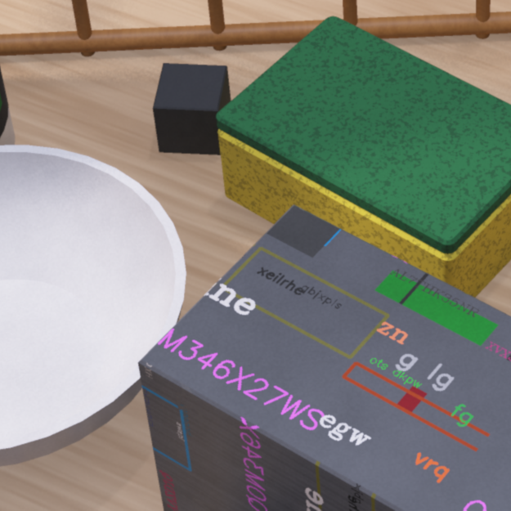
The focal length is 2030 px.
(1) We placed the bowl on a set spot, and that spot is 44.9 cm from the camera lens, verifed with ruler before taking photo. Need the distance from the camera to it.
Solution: 44.9 cm.
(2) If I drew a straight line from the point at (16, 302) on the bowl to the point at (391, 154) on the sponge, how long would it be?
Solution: 8.9 cm.
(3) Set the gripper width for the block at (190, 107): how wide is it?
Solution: 1.6 cm.
